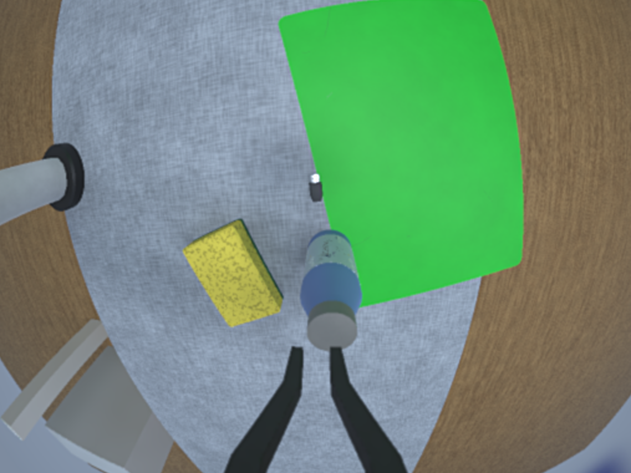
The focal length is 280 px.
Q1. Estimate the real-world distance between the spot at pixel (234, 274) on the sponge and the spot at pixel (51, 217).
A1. 1454 millimetres

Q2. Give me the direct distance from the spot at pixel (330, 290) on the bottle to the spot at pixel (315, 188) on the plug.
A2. 113 millimetres

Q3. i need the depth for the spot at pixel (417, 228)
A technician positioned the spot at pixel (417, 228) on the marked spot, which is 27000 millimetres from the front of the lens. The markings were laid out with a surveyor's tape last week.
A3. That 27000 millimetres doesn't fit this picture. I'd estimate 266 millimetres.

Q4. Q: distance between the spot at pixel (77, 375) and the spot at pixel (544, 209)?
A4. 3069 millimetres

